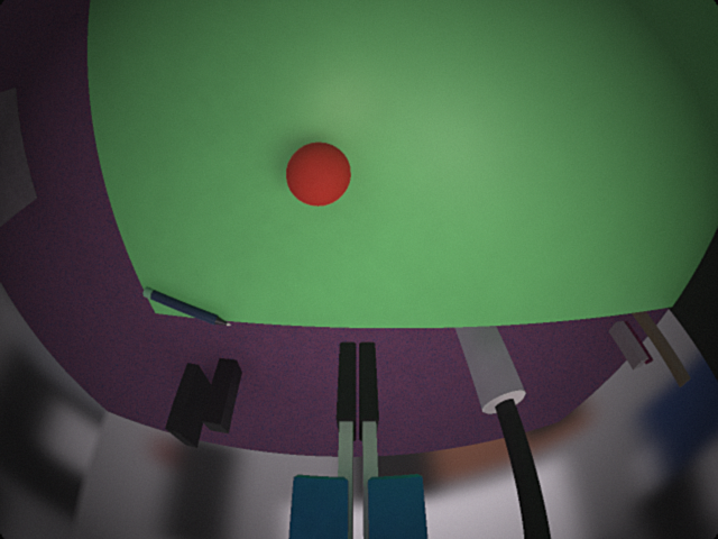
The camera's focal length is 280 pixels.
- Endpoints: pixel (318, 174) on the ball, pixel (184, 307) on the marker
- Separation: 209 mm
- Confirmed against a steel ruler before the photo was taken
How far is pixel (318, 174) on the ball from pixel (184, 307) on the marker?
209 mm
